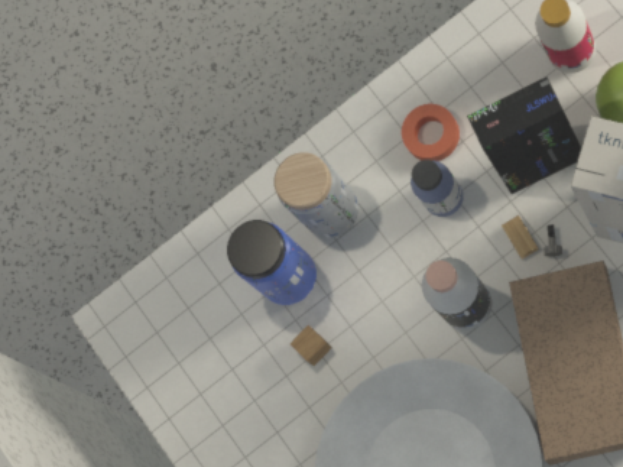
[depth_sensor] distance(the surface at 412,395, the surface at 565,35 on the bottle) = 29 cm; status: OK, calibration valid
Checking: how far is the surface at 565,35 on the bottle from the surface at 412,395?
29 cm
